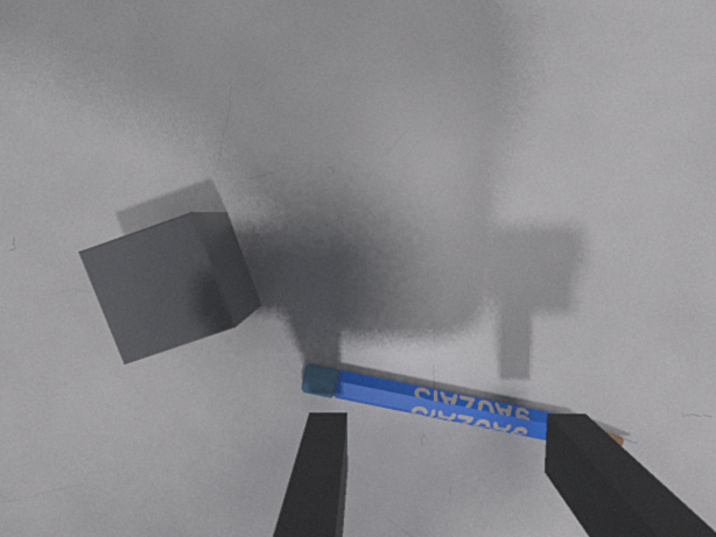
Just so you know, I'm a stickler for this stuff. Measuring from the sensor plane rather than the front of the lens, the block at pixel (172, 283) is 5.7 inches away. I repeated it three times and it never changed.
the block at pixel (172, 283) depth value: 5.7 inches
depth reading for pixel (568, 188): 6.9 inches
